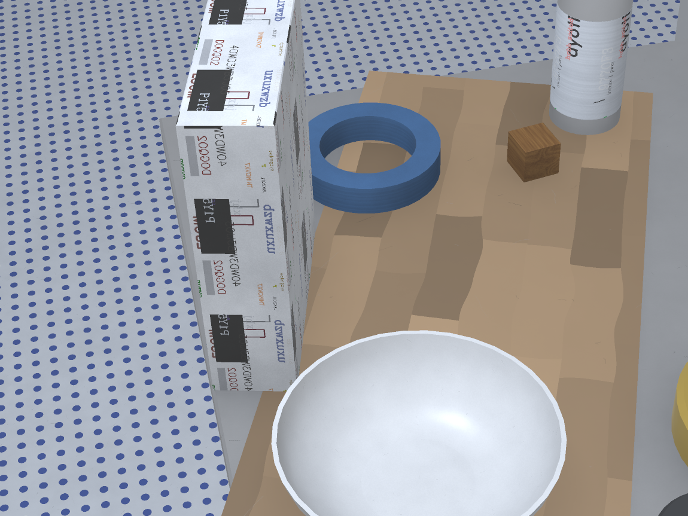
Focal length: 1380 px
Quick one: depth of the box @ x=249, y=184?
80.5 centimeters
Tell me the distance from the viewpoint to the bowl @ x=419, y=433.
88.1 centimeters
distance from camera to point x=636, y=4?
290.4 centimeters
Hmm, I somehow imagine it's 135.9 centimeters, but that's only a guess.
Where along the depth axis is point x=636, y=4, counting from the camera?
290.4 centimeters
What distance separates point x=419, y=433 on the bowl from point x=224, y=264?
16.5 centimeters
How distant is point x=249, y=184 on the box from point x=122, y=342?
142.7 centimeters
